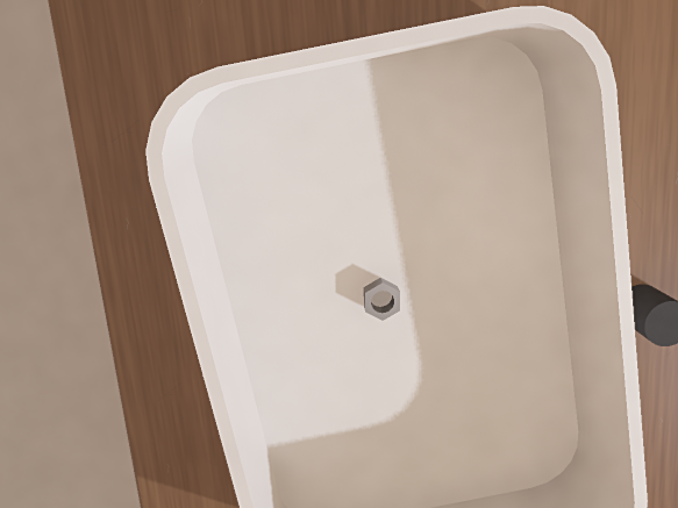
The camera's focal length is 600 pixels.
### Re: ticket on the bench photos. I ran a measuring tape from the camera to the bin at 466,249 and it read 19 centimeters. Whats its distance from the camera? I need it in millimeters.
190mm.

